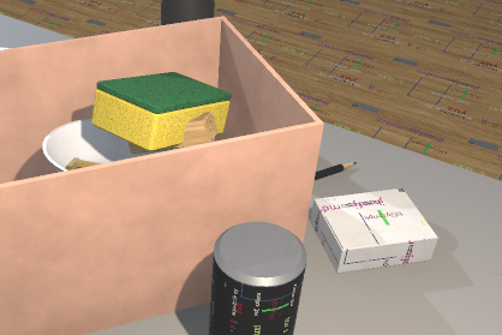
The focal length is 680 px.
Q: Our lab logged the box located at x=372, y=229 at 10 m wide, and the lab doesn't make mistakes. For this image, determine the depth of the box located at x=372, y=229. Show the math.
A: 10 m can't be right, so I'll go by the picture.
Actual size ≈ 10.0 cm
Endpoints: (318, 236), (426, 223)
Size in the image = √((426 − 318)² + (236 − 223)²) = 109 px
Depth = focal length × actual size / size in the image = 680 × 10.0 / 109 = 62.4 cm
